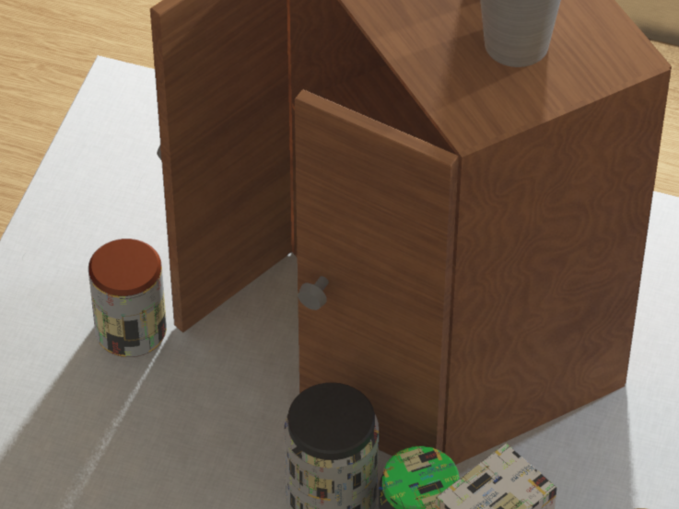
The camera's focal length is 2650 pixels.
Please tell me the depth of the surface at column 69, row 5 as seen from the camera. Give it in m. That's 3.9 meters.
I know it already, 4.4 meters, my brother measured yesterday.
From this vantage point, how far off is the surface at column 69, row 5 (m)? No need to estimate: it's 4.4 meters.
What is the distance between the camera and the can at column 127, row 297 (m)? The camera is 2.97 meters from the can at column 127, row 297.
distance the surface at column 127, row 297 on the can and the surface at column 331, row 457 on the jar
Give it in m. I get 0.33 meters.
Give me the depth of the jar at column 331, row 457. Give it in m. That's 2.8 meters.
